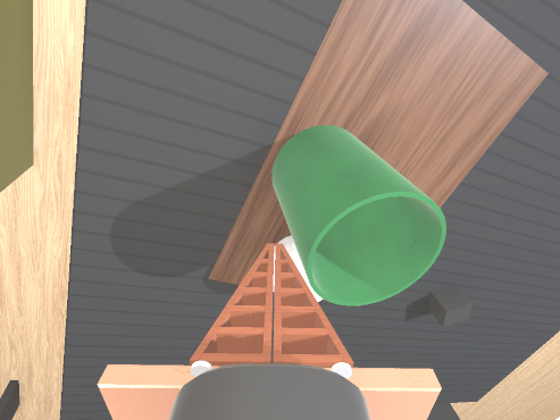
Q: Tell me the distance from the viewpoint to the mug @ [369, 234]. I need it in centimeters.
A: Around 24.3cm
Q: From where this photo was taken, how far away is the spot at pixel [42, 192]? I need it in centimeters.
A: Around 88.8cm
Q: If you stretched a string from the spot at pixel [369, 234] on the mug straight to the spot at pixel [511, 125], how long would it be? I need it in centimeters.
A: Around 18.9cm
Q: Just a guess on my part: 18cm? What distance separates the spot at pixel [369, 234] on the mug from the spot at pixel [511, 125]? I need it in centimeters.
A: Around 18.9cm
